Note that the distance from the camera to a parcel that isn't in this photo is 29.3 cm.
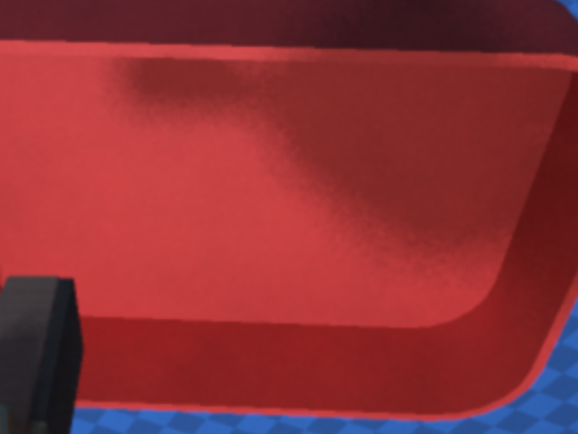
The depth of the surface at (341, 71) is 27.3 cm.
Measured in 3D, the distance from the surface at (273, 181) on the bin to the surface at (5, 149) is 11 cm.
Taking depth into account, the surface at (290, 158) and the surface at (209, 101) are 4.2 cm apart.
